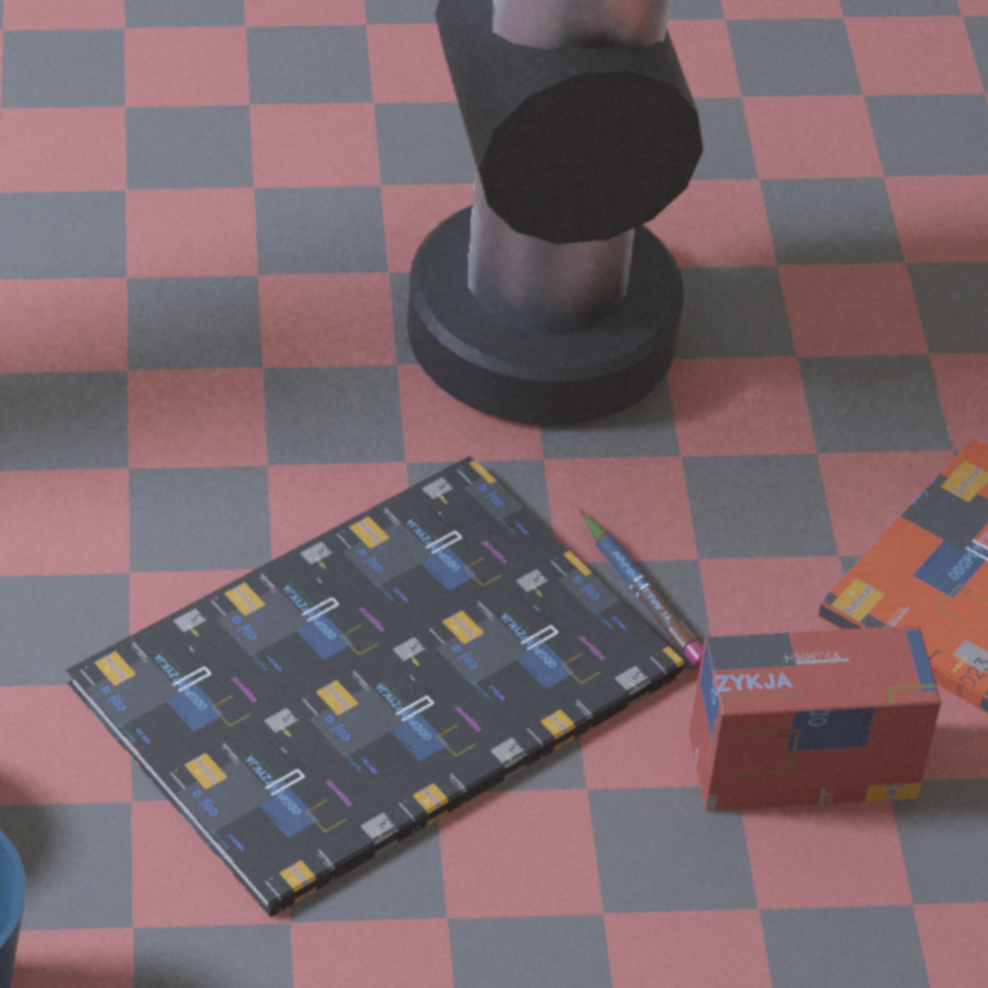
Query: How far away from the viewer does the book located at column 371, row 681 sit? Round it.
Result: I'd say 127 centimetres.
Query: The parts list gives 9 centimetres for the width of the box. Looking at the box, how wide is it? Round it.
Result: 9 centimetres
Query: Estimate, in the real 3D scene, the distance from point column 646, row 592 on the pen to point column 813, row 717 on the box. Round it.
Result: Straight line: 12 centimetres.
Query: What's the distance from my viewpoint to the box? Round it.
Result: That's 112 centimetres.
